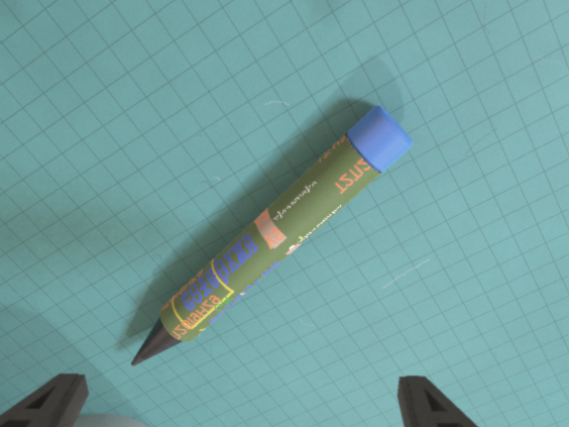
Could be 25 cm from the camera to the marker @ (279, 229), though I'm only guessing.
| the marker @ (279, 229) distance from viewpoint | 18 cm |
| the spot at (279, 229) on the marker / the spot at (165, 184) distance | 5 cm |
